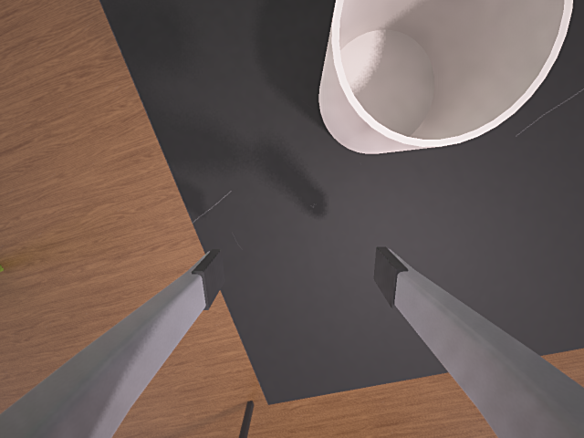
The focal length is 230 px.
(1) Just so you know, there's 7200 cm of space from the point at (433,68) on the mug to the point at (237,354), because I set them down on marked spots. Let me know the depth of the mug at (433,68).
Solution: About 17 cm.
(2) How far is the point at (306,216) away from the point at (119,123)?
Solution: About 126.9 cm.
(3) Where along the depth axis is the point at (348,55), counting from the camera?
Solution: About 17.2 cm.
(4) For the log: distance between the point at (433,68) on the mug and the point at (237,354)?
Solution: I think there's been a mix-up: it looks like 155 cm, not 7200 cm.
